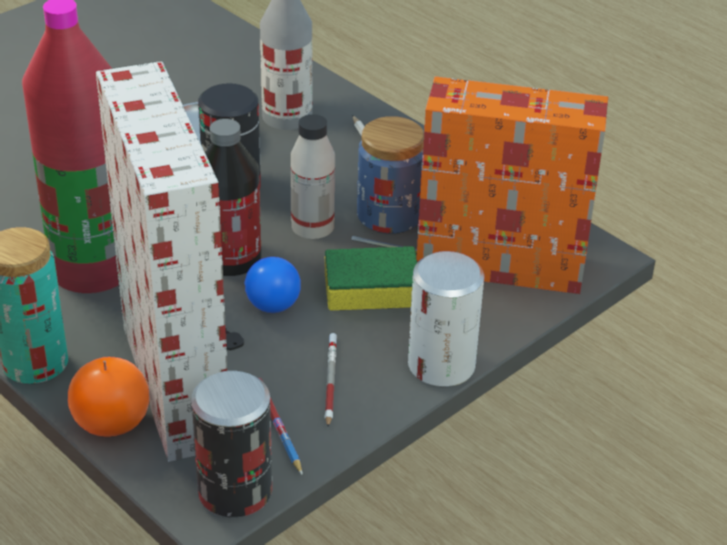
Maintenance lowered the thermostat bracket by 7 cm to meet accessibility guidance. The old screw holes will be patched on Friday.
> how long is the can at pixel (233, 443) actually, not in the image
13 cm
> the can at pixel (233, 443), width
6 cm
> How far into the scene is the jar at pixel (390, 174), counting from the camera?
153 cm
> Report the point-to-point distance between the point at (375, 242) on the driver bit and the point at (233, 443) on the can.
42 cm
